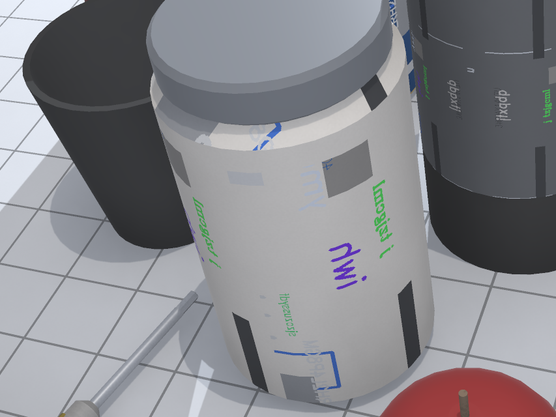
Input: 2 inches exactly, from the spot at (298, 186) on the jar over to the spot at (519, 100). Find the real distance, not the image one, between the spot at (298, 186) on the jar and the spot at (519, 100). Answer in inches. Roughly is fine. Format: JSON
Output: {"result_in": 2}
